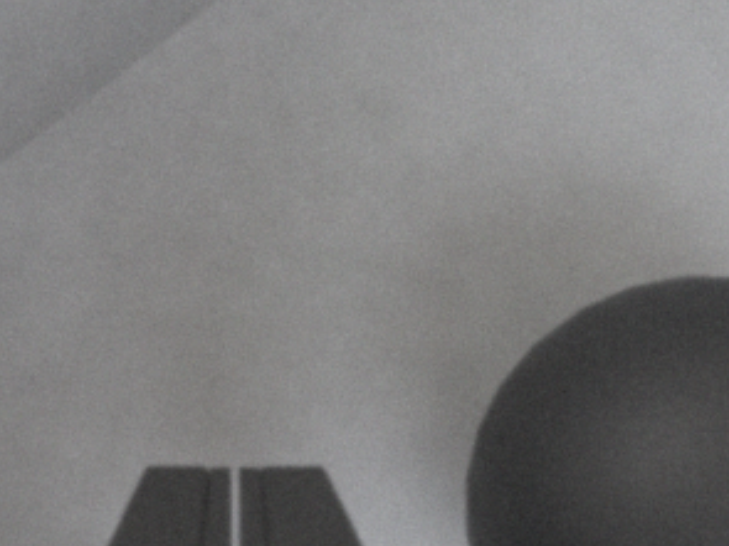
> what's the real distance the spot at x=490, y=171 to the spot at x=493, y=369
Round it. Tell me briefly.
Straight line: 1in.
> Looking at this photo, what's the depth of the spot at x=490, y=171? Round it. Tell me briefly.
Depth: 6in.
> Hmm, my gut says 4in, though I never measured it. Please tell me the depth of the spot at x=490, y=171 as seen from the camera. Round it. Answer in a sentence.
I'd estimate 6in.
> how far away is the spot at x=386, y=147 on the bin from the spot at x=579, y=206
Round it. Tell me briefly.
1in or so.
